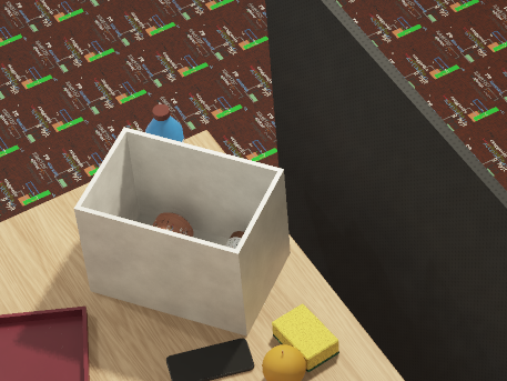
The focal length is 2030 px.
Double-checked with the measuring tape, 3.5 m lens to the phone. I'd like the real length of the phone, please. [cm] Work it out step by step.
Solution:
Depth = 350.0 cm (given)
Edges: (170, 372), (250, 352)
Apparent size = √((250 - 170)² + (372 - 352)²) = 82 px
Real size = depth × apparent size / focal length = 350.0 × 82 / 2030 = 14.1 cm
